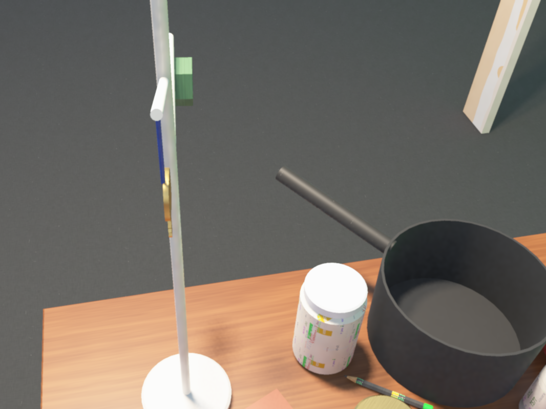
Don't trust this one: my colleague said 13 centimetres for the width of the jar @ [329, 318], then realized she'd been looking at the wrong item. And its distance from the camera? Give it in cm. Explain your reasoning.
Actual size ~ 7.2 cm
Edges: (297, 310), (360, 326)
Size in the image = sqrt((360 - 297)**2 + (326 - 310)**2) = 65 px
Focal length ~ 600 px
Distance = focal length * actual size / size in the image = 600 * 7.2 / 65 = 66.5 cm
